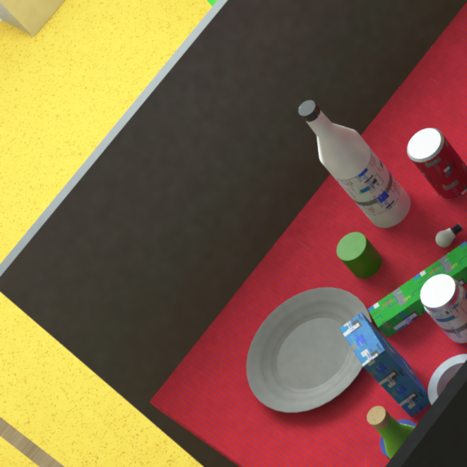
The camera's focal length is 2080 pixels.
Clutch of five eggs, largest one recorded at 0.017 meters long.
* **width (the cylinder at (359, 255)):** 0.06 meters
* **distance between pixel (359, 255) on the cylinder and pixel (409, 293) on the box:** 0.12 meters
